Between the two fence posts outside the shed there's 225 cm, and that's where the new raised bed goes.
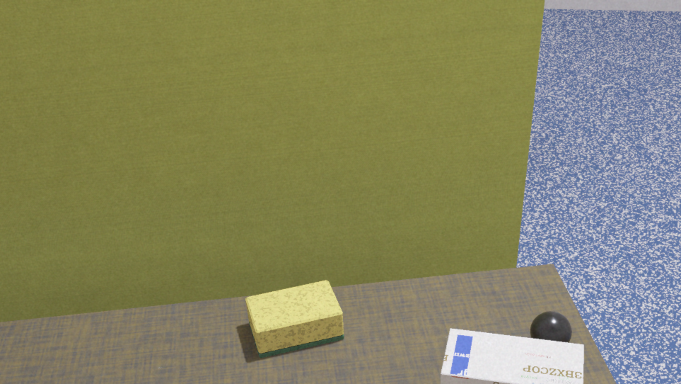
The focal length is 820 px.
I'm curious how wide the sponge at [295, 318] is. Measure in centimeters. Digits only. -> 7
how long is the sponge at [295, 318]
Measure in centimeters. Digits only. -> 10
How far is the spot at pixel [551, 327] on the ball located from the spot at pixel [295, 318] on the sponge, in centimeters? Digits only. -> 26.8
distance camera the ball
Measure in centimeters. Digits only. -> 85.1
